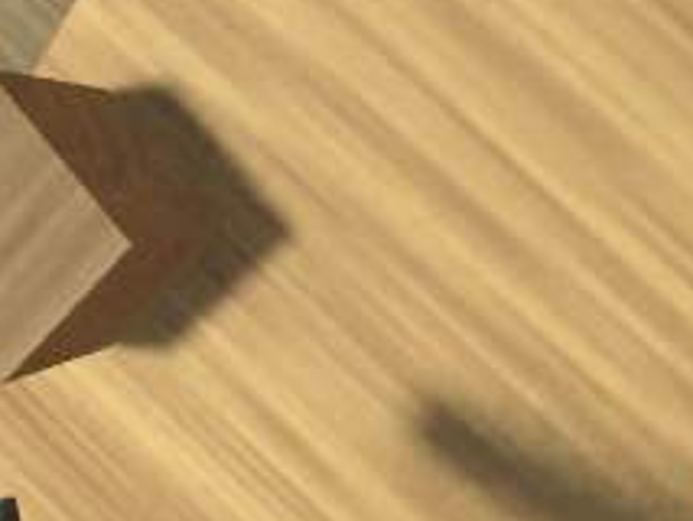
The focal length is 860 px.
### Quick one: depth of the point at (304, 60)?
17.1 cm

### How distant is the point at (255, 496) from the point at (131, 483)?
3.1 cm

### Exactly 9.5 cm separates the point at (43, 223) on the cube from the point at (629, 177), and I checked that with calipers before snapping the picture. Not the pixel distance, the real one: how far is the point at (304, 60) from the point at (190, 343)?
5.8 cm

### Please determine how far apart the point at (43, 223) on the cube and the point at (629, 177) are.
9.5 cm

